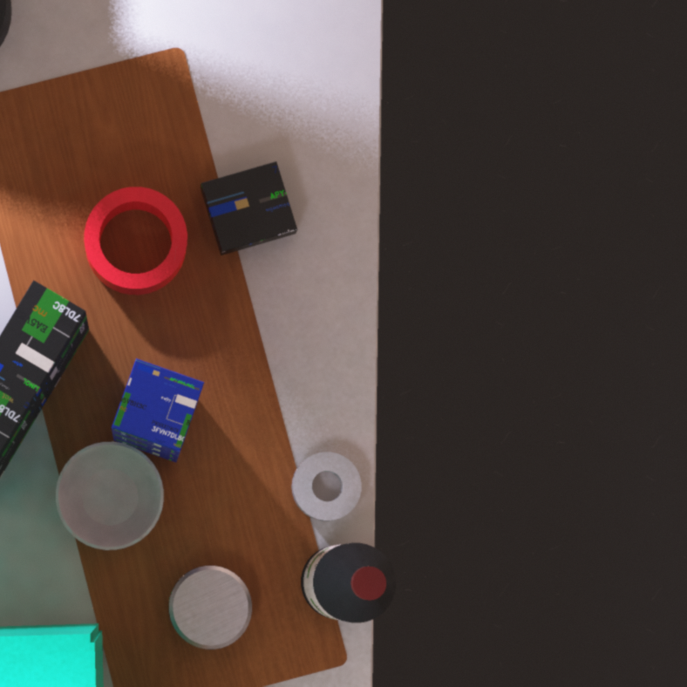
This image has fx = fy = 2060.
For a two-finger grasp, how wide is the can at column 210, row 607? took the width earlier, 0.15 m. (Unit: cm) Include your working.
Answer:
Real span: about 15.0 cm (your figure)
There's nothing to calculate: the width is 15.0 cm.
